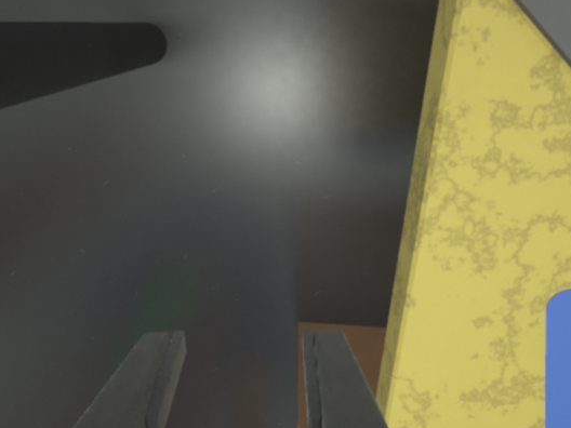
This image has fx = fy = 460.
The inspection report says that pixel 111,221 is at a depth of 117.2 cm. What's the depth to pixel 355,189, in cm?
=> Around 112.8 cm
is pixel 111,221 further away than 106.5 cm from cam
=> Yep
